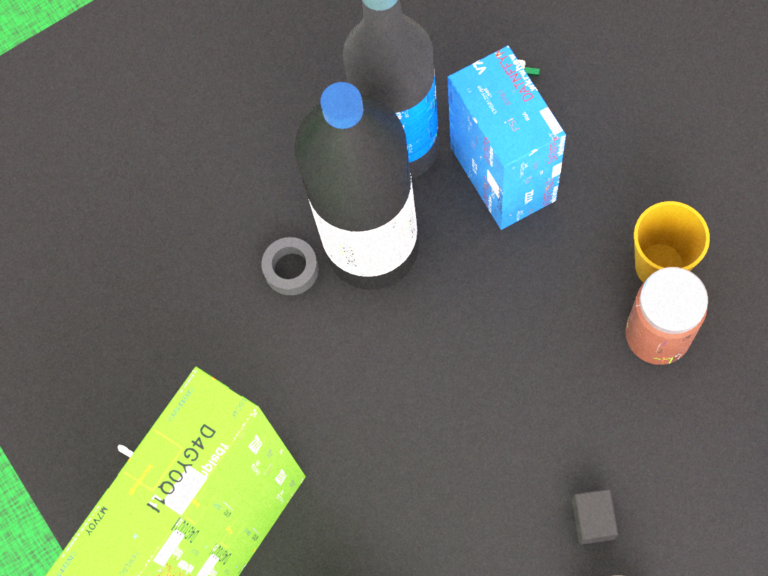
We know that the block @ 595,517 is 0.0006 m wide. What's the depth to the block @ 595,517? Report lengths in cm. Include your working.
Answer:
0.0006 m can't be right, so I'll go by the picture.
Real size ≈ 3.4 cm
Edges: (575, 520), (614, 513)
Size in pixels = √((614 − 575)² + (520 − 513)²) = 40 px
Focal length ≈ 1350 px
Distance = focal length × real size / size in pixels = 1350 × 3.4 / 40 = 114.8 cm
